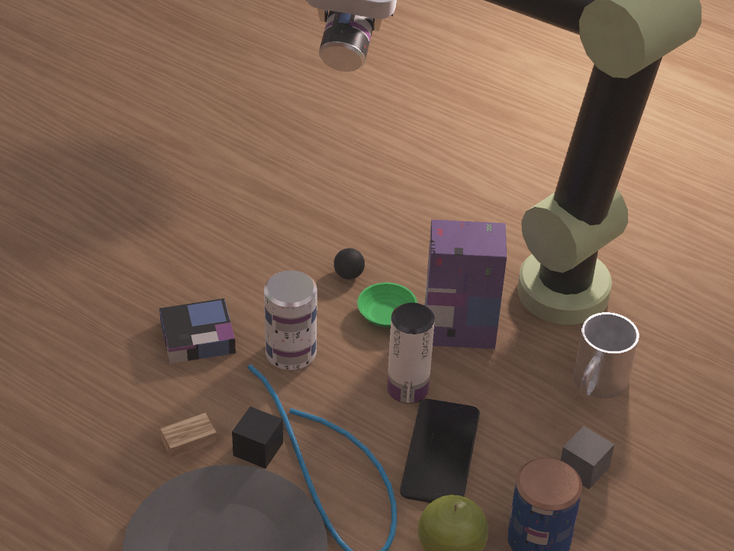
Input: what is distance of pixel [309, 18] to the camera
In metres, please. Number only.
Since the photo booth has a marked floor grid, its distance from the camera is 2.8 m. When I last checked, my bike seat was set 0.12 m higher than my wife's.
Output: 2.8
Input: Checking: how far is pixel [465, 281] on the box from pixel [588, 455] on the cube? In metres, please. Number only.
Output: 0.3
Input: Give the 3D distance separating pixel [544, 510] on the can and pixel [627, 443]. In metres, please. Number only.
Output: 0.3
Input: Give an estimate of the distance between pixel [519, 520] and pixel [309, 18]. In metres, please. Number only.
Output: 1.2
